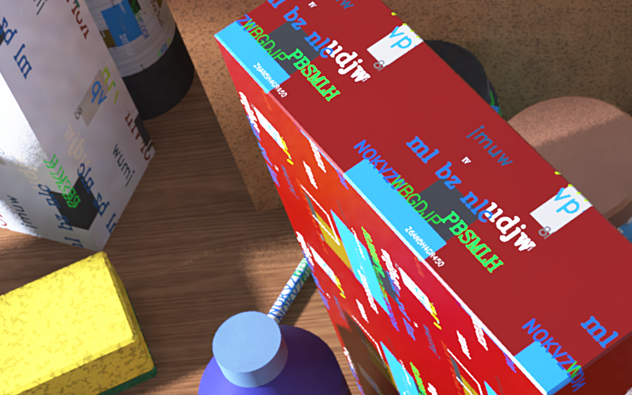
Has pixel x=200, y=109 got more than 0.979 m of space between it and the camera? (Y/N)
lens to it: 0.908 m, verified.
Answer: N
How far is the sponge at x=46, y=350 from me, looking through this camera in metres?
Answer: 0.807
